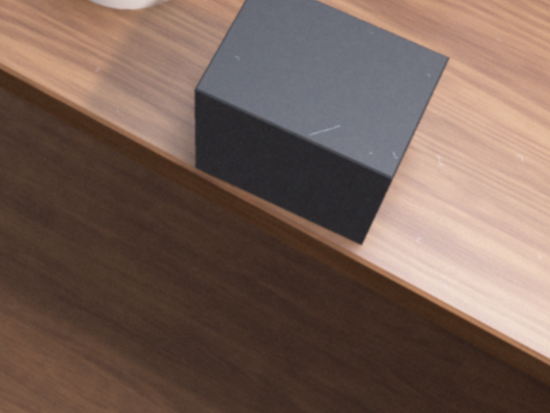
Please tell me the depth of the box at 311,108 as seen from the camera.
405 mm
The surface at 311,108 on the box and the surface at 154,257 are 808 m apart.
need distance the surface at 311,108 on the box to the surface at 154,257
That 808 m doesn't fit this picture. I'd estimate 808 mm.
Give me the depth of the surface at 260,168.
445 mm
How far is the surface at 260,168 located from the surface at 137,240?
770 mm
